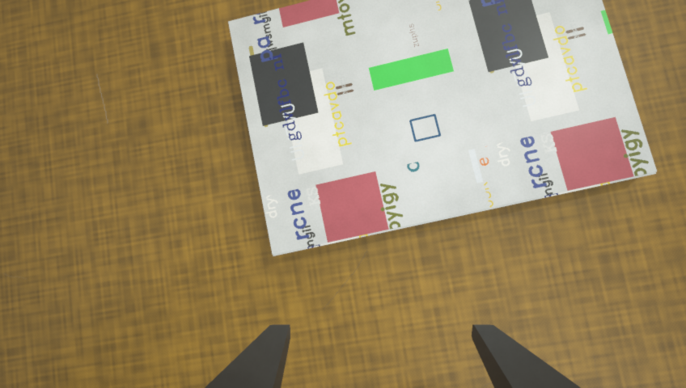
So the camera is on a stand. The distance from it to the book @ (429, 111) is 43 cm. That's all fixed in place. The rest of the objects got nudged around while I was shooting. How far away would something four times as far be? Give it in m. 1.72m
